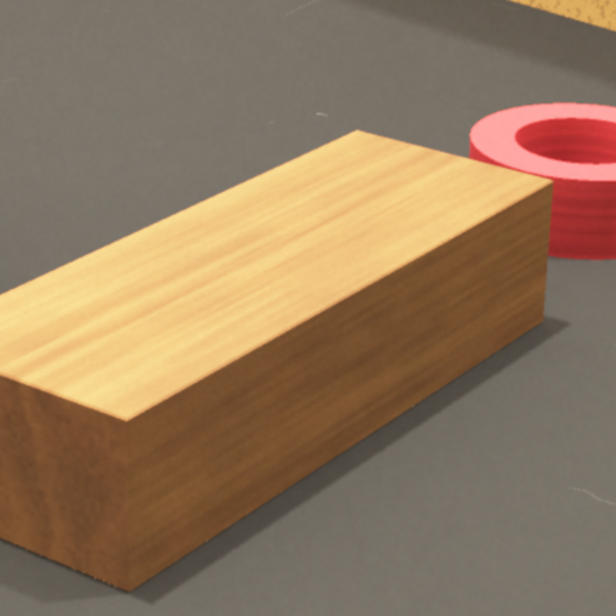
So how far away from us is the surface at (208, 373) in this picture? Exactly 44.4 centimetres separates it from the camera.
44.4 centimetres

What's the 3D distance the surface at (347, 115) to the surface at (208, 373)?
28.6 centimetres

